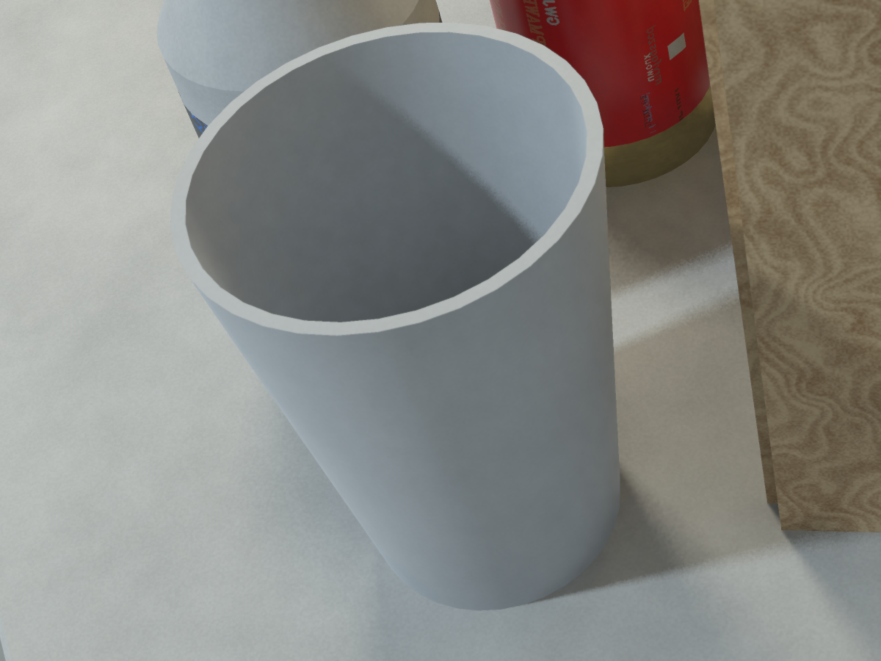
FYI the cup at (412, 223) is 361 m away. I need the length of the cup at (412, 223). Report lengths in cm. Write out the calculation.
361 m can't be right, so I'll go by the picture.
Depth ≈ 36.1 cm
Opposite edges: (379, 28), (406, 584)
Span in the image = √((406 − 379)² + (584 − 28)²) = 557 px
Focal length ≈ 1670 px
Physical span = depth × span in the image ÷ focal length = 36.1 × 557 ÷ 1670 = 12.0 cm
